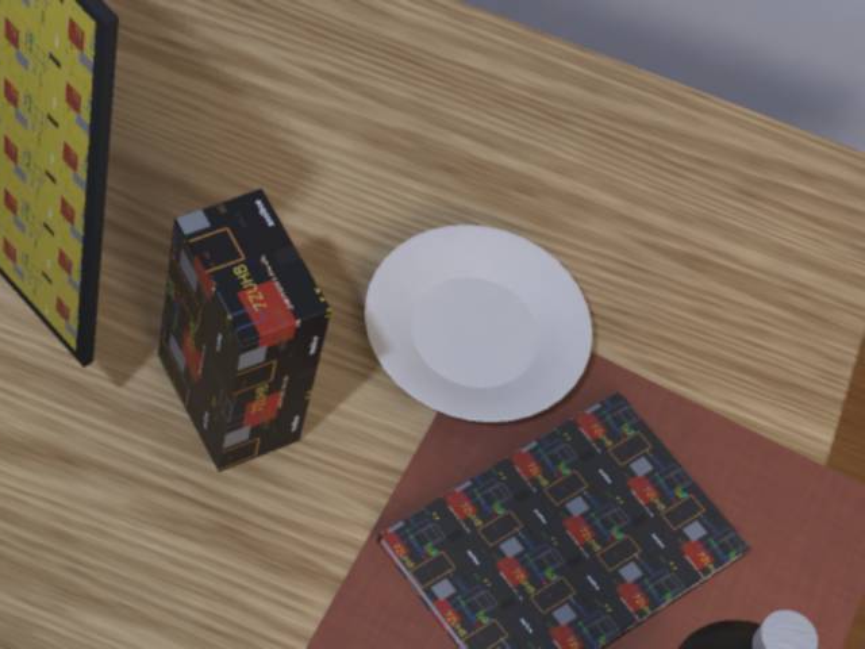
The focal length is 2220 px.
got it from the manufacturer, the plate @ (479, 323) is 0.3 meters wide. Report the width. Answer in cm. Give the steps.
Actual size = 30.0 cm (from the question)
There's nothing to calculate: the width is 30.0 cm.
